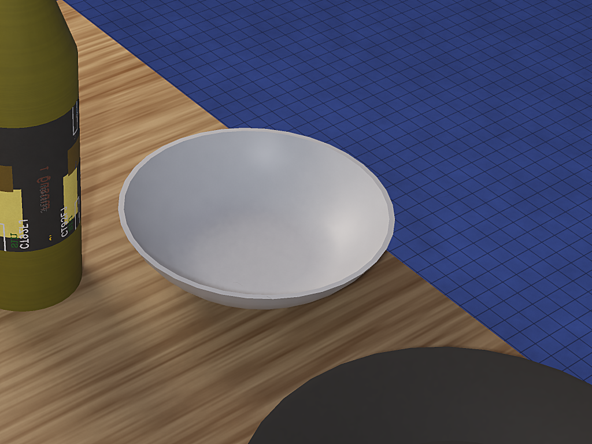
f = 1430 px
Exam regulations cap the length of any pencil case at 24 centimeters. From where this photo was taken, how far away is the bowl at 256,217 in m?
0.806
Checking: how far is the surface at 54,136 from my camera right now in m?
0.677
